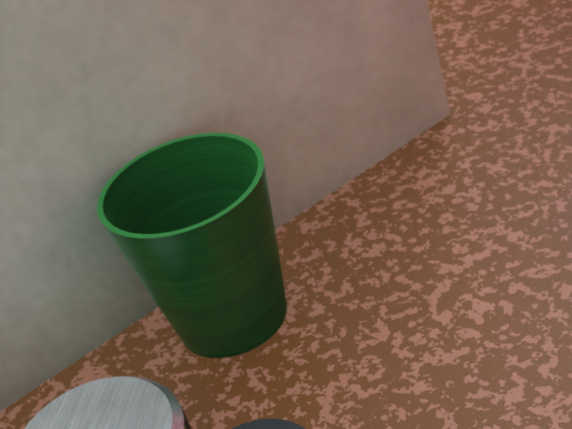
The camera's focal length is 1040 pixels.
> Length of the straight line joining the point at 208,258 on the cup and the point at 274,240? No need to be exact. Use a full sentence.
The straight-line distance between the point at 208,258 on the cup and the point at 274,240 is 2 inches.
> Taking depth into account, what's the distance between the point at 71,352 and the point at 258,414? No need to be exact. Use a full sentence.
In the real scene, the point at 71,352 and the point at 258,414 are separated by 5 inches, point to point.
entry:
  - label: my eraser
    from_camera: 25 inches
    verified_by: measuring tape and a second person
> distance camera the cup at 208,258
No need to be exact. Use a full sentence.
The z-distance from the camera to the cup at 208,258 is 19 inches.
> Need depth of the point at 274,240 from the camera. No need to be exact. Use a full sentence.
The point at 274,240 is at a depth of 21 inches.
